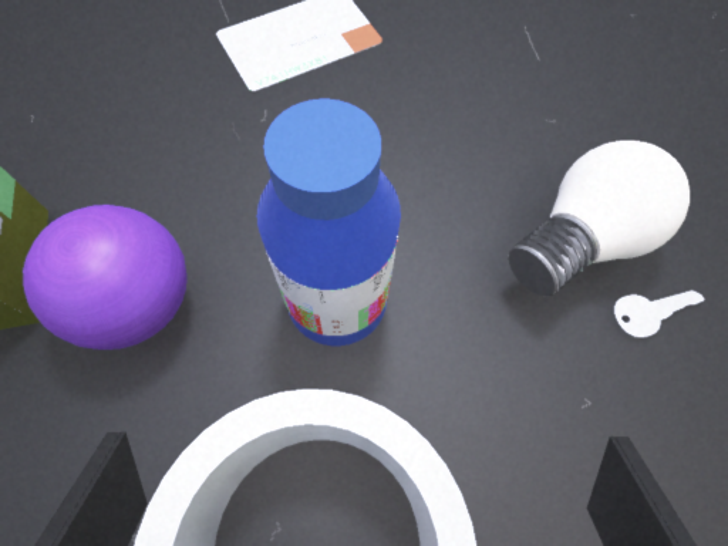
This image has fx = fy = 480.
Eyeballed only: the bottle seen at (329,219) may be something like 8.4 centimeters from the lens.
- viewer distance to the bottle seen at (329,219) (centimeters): 12.9
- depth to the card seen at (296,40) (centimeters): 28.7
